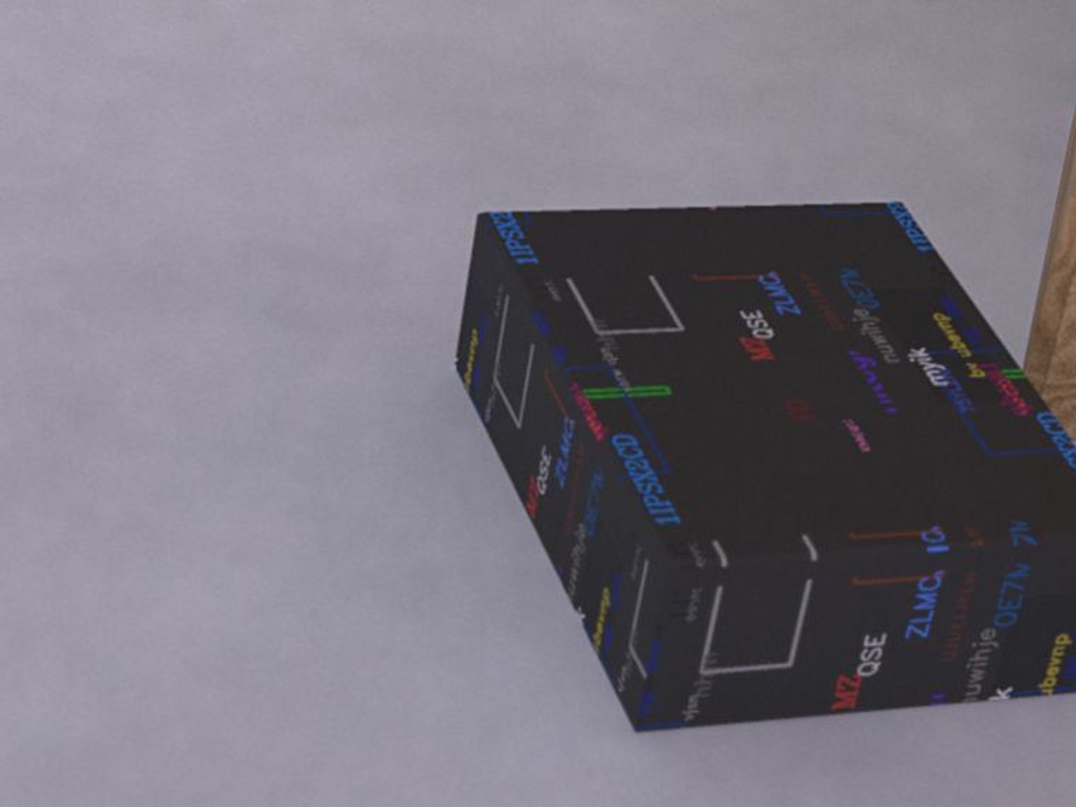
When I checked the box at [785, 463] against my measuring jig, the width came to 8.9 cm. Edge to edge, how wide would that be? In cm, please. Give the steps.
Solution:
True size ≈ 8.9 cm, as given
Answer: 8.9 cm
